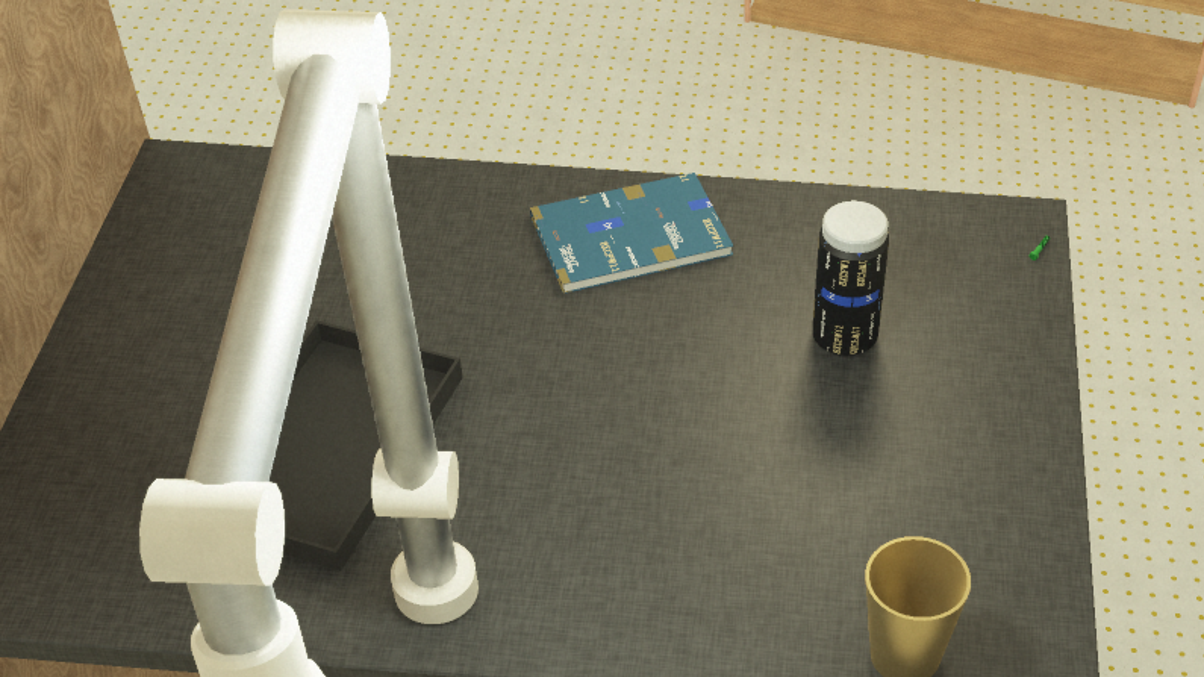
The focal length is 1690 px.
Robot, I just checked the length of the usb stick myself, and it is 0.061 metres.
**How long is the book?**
0.18 metres

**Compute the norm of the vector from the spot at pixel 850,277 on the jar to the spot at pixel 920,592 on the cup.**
0.33 metres

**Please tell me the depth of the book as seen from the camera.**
1.76 metres

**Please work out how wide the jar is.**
0.06 metres

